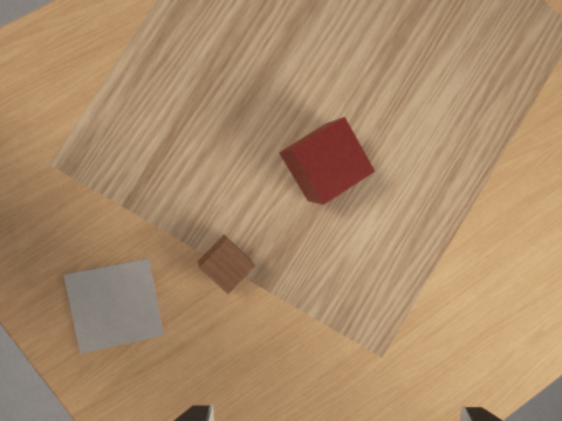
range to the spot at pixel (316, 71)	44.8 centimeters
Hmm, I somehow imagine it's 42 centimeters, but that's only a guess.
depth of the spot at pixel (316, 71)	44.8 centimeters
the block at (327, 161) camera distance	40.1 centimeters
